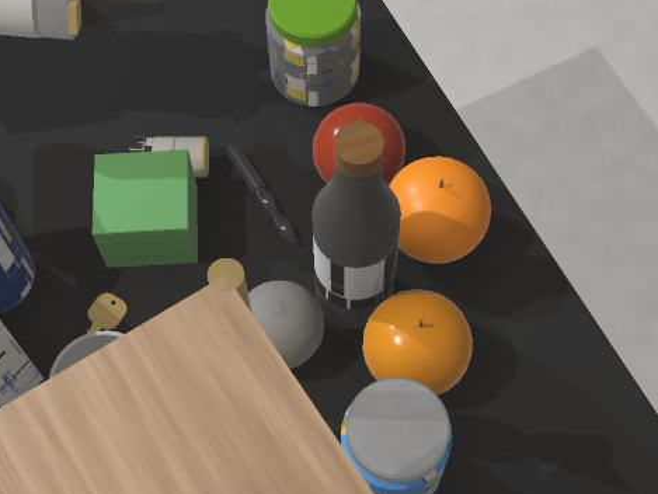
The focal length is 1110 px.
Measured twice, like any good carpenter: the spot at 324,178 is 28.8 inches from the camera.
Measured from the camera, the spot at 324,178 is 28.8 inches away.
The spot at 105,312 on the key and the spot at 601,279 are 37.1 inches apart.
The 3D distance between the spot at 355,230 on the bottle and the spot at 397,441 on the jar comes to 4.5 inches.
